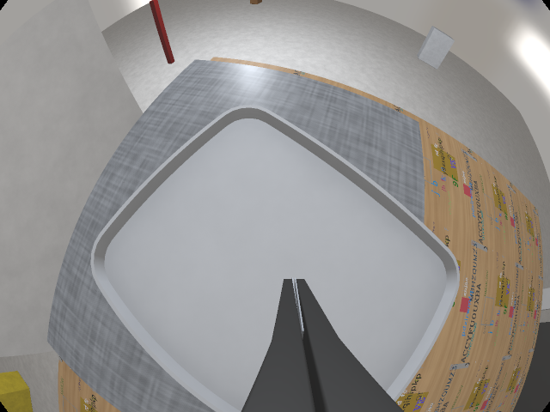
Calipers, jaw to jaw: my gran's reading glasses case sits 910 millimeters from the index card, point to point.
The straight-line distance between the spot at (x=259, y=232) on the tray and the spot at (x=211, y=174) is 71 millimeters.
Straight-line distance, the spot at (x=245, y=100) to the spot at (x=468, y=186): 329 millimeters.
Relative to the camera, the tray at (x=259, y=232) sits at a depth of 171 millimeters.
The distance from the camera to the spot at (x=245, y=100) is 229 millimeters.
